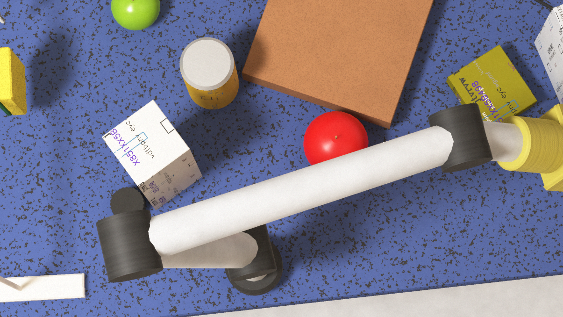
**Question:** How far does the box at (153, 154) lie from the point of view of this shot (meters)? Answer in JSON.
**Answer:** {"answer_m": 1.82}

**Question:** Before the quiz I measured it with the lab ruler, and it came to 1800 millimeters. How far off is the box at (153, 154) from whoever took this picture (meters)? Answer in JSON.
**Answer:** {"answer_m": 1.8}

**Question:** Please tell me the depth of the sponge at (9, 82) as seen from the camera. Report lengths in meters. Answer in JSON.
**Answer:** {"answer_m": 1.86}

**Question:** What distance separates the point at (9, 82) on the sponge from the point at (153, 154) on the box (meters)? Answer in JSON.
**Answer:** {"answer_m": 0.2}

